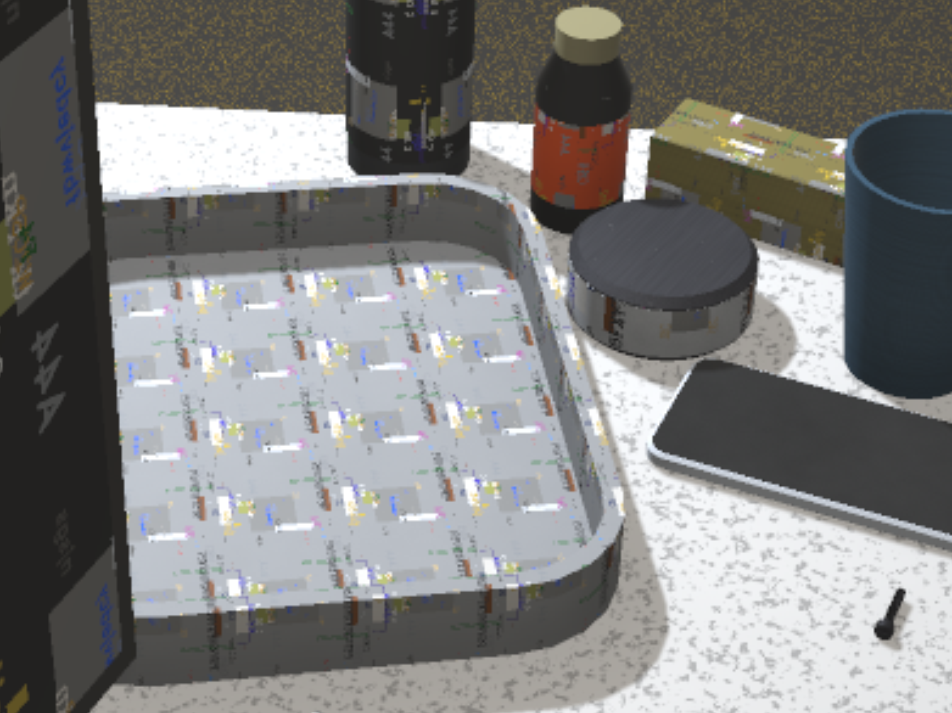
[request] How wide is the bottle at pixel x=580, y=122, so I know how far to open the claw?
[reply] roughly 44mm
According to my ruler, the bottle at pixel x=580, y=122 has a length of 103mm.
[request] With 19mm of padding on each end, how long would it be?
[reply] 141mm
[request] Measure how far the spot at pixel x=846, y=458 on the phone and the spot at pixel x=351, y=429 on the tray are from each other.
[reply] roughly 207mm
